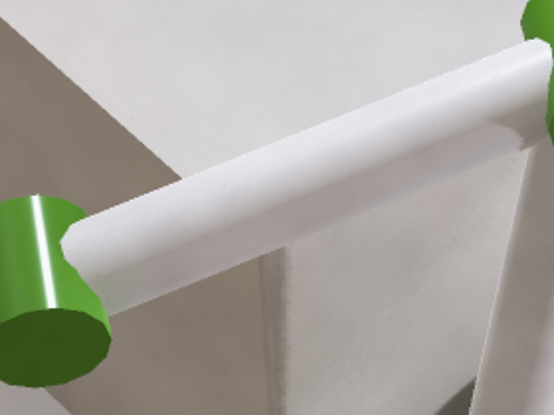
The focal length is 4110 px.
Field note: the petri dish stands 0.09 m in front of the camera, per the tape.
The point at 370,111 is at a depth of 1.66 m.
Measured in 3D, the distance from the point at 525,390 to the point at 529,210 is 0.12 m.
